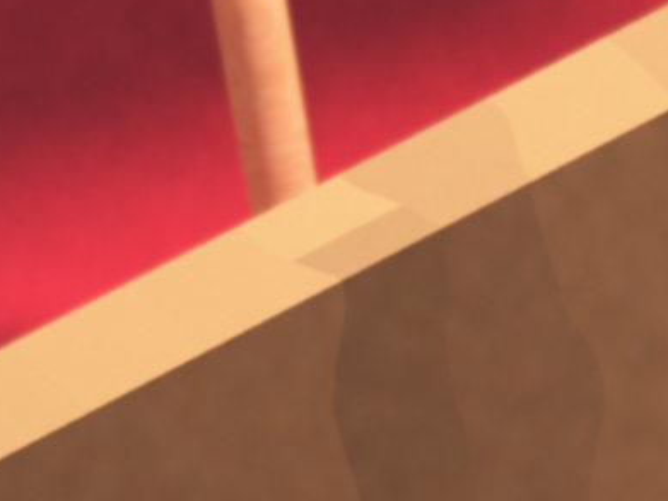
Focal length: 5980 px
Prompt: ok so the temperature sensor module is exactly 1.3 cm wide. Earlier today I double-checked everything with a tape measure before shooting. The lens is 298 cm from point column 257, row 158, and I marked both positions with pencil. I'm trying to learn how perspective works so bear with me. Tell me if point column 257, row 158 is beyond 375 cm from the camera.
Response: nope

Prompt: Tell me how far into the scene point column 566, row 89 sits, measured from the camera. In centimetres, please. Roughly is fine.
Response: 105

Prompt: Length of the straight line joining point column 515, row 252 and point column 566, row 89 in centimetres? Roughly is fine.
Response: 3

